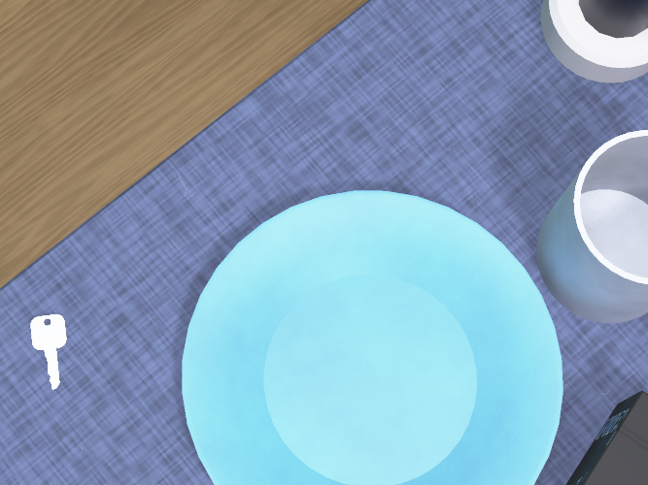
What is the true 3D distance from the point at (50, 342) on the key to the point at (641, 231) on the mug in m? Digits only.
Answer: 0.334
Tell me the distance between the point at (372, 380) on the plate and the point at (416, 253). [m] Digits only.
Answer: 0.074
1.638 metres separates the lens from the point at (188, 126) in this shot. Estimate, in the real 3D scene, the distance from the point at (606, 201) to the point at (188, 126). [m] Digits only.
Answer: 0.801
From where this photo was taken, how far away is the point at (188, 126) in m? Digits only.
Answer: 1.638
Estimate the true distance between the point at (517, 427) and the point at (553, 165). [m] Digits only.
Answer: 0.152
